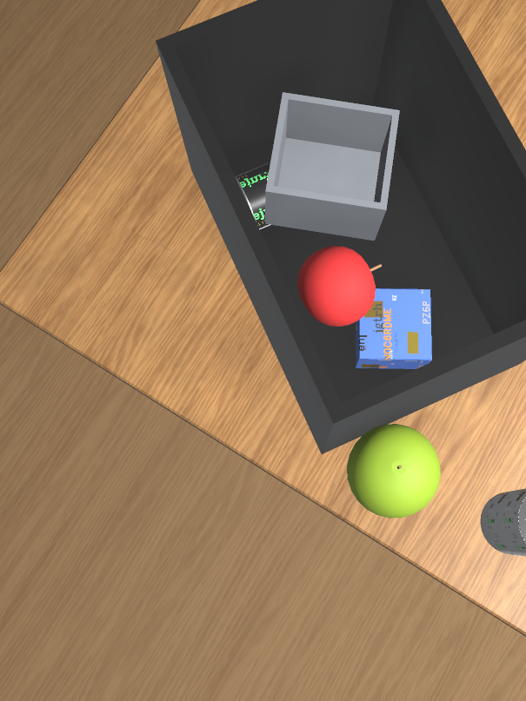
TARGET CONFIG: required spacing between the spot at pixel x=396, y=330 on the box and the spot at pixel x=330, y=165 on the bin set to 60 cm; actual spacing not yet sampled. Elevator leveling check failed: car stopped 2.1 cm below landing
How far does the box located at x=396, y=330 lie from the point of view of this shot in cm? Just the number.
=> 71.8
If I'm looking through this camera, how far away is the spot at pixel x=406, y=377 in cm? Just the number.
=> 53.5
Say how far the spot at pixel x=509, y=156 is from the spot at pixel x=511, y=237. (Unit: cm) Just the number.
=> 7.6
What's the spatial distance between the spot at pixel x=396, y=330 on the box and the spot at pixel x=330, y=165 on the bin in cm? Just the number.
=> 15.9
